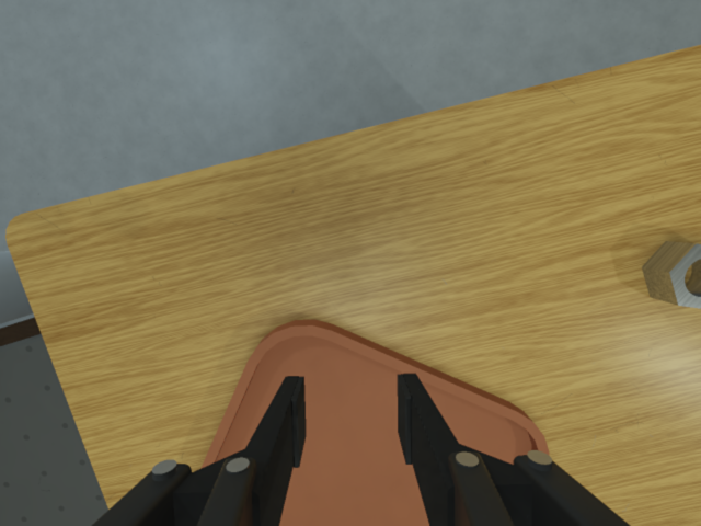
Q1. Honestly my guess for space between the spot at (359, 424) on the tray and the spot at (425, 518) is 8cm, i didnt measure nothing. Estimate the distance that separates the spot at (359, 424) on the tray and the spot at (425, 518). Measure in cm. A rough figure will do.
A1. I'd say 9cm.

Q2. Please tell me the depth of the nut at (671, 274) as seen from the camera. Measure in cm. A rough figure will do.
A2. 21cm, roughly.

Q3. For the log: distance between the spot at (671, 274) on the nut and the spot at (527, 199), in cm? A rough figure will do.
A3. About 9cm, straight-line.

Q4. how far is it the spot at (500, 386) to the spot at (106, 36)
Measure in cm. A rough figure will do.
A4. My estimate is 146cm.

